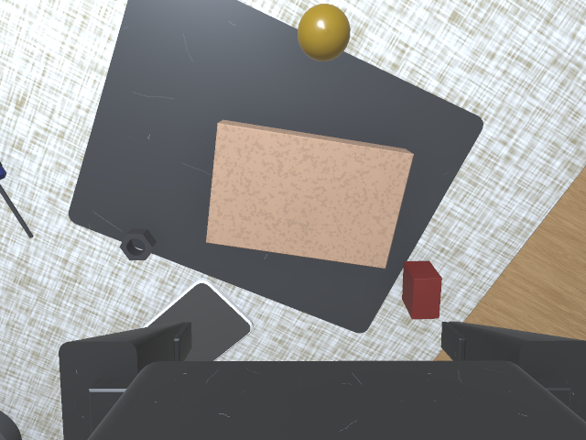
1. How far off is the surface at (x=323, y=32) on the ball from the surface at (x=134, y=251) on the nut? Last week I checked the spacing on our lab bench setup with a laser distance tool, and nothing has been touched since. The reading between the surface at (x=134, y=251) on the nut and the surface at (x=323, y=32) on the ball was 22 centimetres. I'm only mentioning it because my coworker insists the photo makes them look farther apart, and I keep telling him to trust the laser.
22 centimetres
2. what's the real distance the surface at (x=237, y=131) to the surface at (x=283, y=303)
15.5 centimetres
